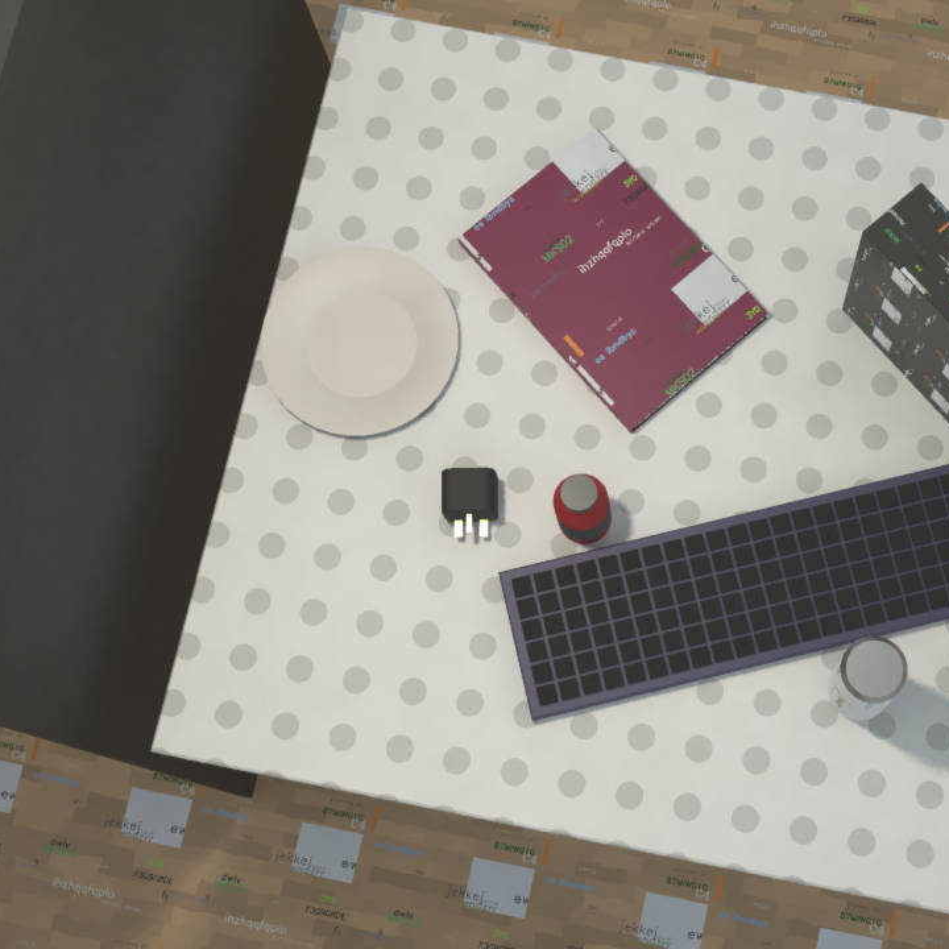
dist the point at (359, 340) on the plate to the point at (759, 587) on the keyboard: 0.42 m
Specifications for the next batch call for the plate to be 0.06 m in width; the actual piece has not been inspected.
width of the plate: 0.17 m
